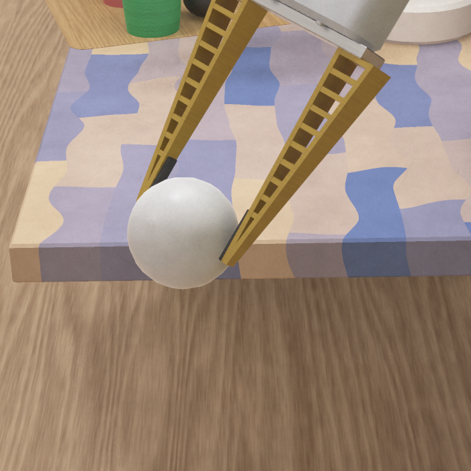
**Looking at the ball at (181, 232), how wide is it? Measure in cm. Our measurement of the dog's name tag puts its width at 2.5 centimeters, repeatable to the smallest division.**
roughly 5 centimeters

